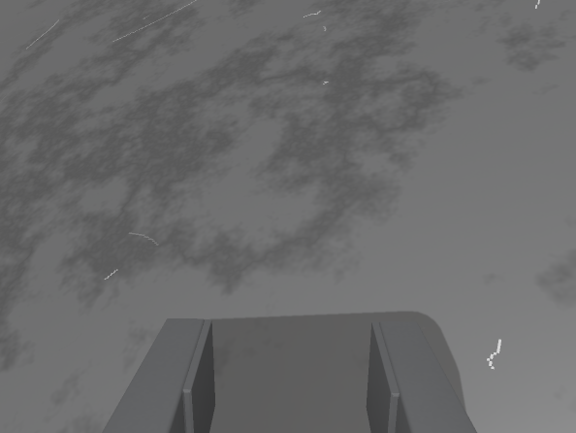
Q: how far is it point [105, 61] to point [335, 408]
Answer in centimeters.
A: 22.4 cm.
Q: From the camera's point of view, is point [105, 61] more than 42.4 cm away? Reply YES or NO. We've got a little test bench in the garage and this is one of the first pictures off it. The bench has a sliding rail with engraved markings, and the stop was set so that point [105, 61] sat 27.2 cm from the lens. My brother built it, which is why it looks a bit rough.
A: NO.
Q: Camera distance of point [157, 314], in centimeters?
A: 15 cm.
